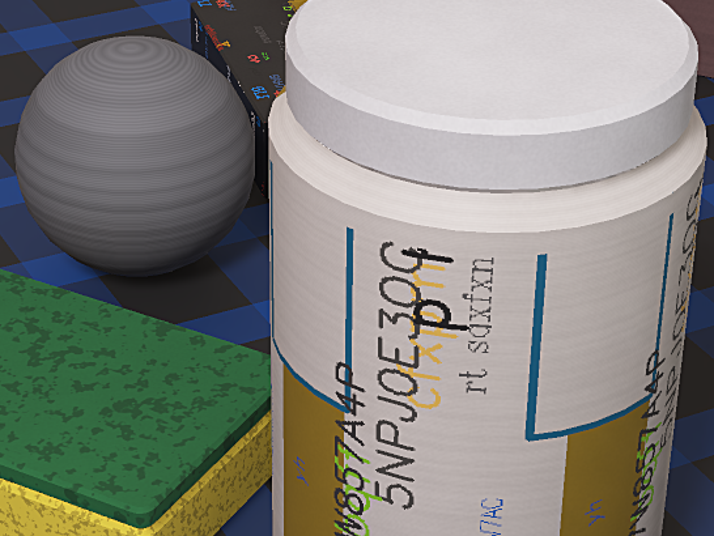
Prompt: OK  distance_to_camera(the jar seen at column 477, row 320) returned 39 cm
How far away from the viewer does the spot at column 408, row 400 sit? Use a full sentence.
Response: The range from the camera to the spot at column 408, row 400 is 40.2 cm.

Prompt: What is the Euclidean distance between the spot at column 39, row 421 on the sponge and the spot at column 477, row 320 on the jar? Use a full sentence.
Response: The segment joining the spot at column 39, row 421 on the sponge and the spot at column 477, row 320 on the jar has a length of 14.1 cm.

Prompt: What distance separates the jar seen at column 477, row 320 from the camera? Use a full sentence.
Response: The camera is separated from the jar seen at column 477, row 320 by 39 cm.

